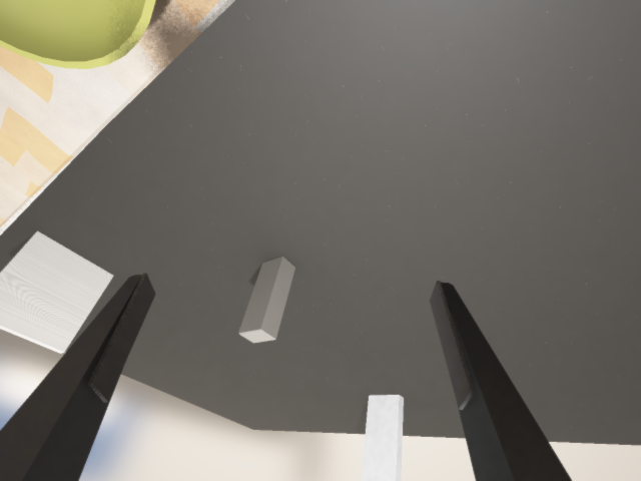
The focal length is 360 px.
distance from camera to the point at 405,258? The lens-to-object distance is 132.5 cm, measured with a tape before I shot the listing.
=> 132.5 cm
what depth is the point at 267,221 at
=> 130.5 cm
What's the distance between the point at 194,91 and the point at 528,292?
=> 132.5 cm
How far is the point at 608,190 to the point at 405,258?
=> 61.9 cm
